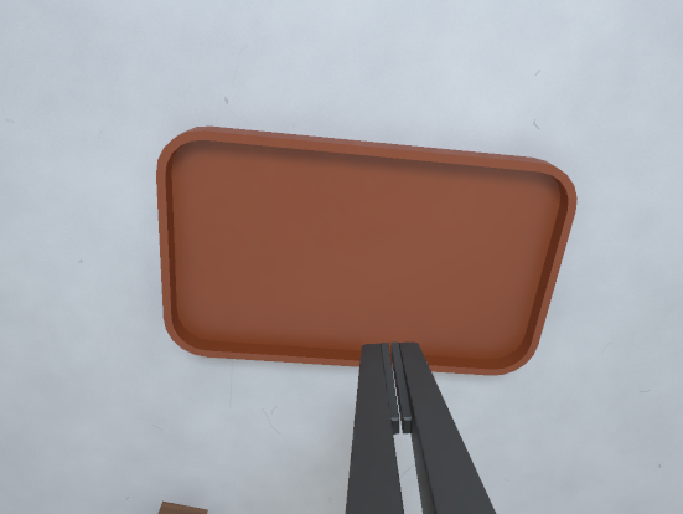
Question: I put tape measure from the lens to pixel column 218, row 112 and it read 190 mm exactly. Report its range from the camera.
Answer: 190 mm

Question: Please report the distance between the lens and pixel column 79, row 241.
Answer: ~211 mm

